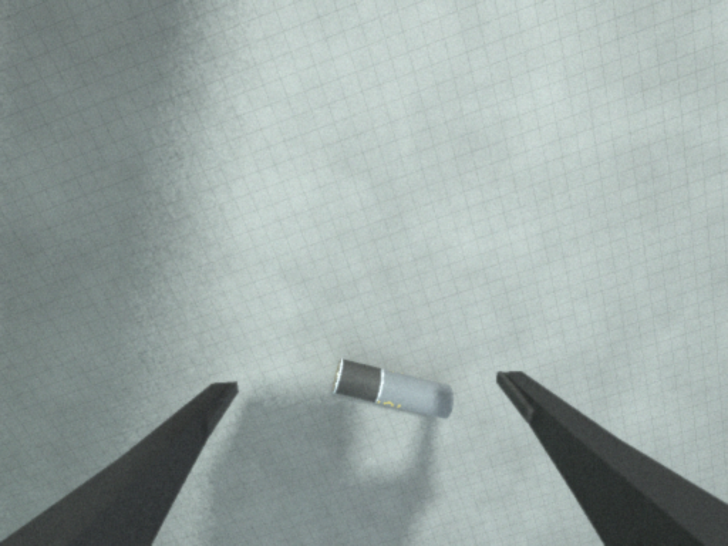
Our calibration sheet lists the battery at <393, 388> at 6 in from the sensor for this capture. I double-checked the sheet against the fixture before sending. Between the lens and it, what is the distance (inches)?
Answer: 6 in
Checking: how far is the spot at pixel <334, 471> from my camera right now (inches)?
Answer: 7.2 in
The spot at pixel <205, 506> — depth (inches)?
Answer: 7.4 in
